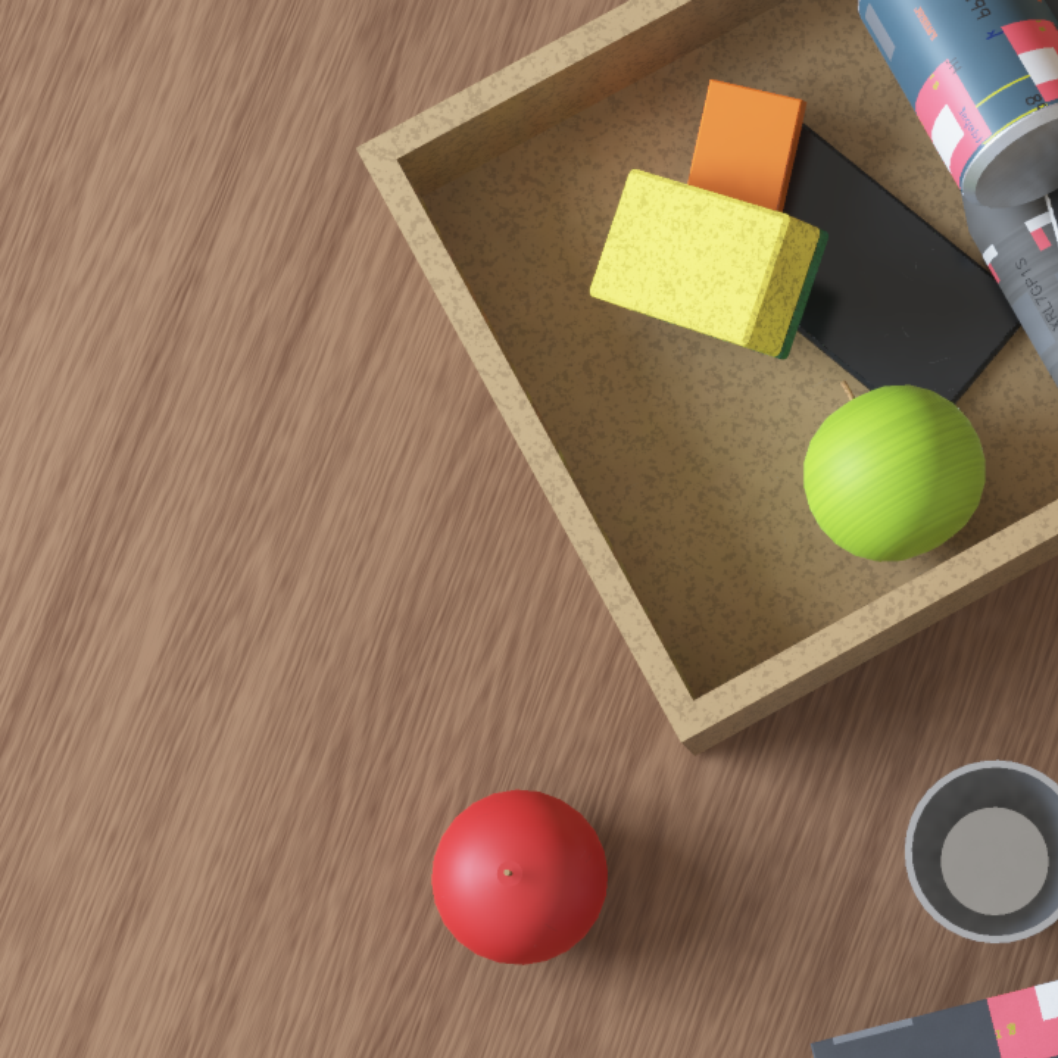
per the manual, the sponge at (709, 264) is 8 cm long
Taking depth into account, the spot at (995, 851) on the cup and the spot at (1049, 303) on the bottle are 20 cm apart.
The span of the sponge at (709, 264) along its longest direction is 8 cm.
